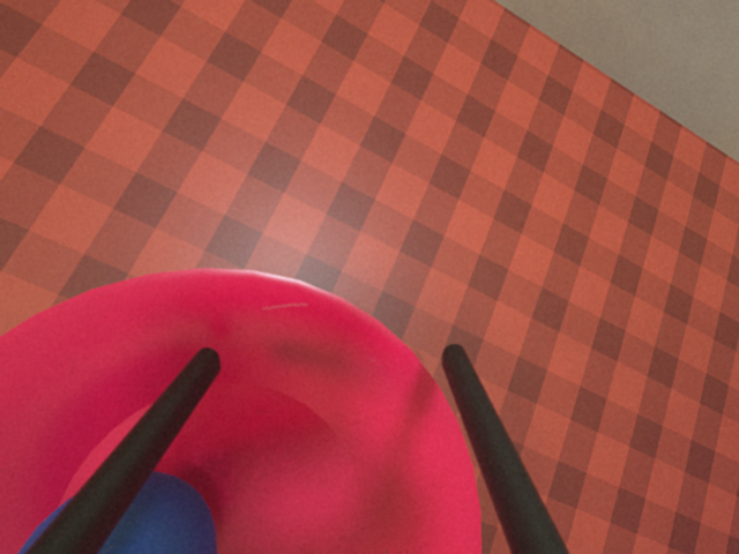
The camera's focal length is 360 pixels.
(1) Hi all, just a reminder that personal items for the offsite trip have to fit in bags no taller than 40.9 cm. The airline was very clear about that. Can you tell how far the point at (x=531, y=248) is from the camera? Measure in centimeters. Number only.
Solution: 15.4
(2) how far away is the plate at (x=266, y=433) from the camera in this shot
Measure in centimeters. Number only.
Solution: 11.8
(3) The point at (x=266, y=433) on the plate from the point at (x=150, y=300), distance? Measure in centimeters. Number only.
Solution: 5.4
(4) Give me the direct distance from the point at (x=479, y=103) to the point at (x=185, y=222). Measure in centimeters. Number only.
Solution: 12.8
